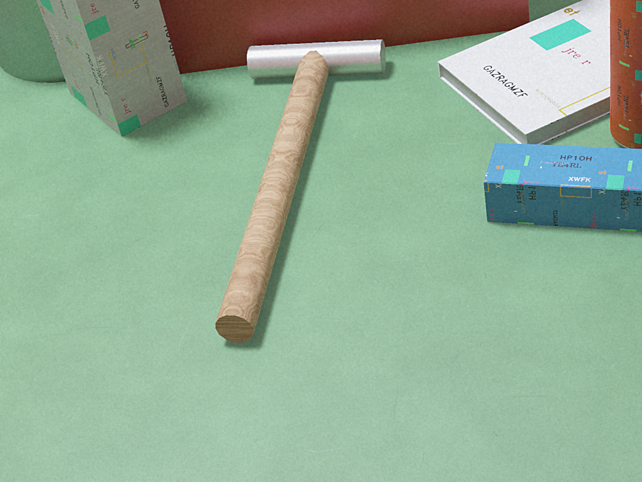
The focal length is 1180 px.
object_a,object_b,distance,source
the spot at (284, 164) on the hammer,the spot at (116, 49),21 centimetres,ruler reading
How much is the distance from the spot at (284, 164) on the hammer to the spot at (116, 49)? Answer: That's given as 21 centimetres.
